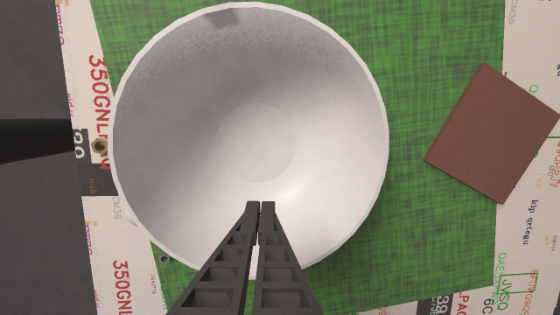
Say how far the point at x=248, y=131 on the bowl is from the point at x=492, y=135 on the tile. 24.7 centimetres.
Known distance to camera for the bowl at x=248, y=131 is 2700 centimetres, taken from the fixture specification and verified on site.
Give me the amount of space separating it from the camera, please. That 2700 centimetres doesn't fit this picture. I'd estimate 21.3 centimetres.
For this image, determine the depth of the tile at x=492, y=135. 23.7 centimetres.
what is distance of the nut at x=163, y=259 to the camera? 22.8 centimetres.
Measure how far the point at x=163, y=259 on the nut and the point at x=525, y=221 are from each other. 39.8 centimetres.
